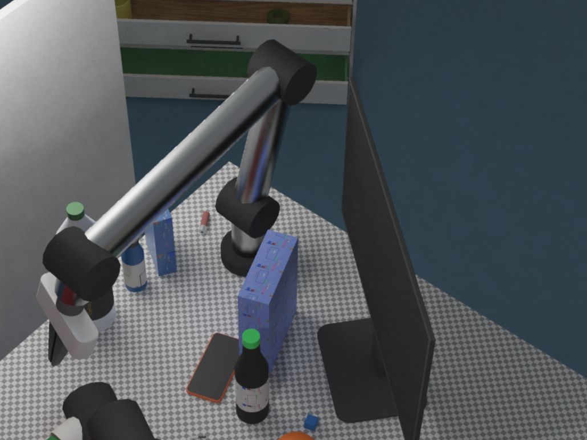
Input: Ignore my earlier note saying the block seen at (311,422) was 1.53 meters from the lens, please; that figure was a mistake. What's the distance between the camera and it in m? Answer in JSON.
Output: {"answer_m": 2.36}
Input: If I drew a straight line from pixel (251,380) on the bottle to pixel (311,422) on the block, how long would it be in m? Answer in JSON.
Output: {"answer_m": 0.16}
